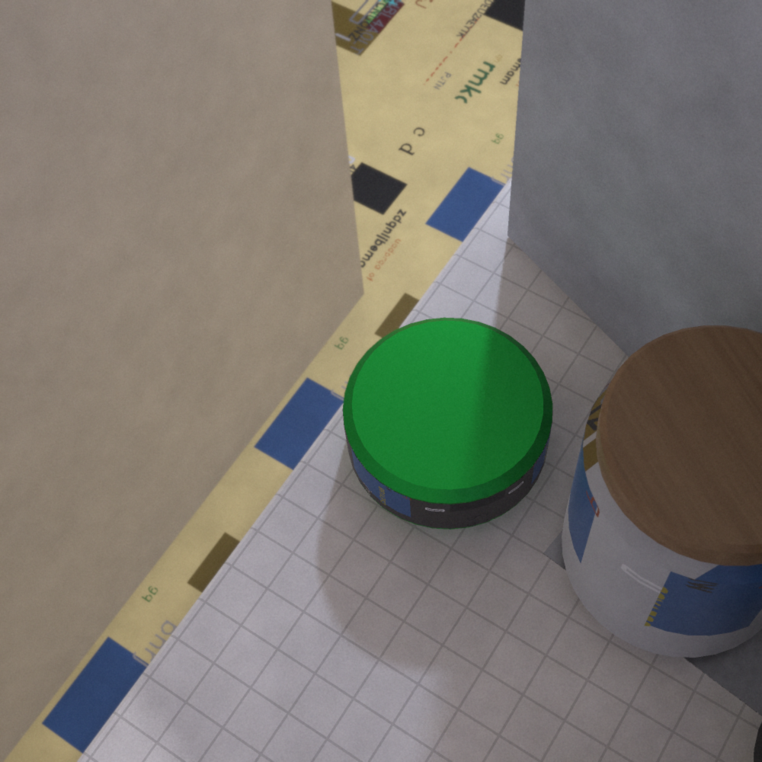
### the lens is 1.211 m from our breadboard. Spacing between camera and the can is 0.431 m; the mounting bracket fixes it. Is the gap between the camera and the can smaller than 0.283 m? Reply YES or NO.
NO.

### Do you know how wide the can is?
0.077 m.

